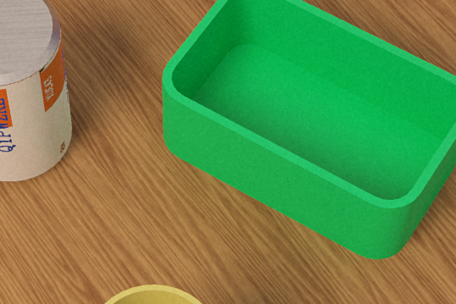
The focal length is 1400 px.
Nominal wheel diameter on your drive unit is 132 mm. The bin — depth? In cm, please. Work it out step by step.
True span ~ 12.0 cm
Opposite edges: (263, 202), (357, 28)
Span in the image = sqrt((357 - 263)**2 + (202 - 28)**2) = 198 px
Distance from the camera = focal length * true span / span in the image = 1400 * 12.0 / 198 = 84.8 cm
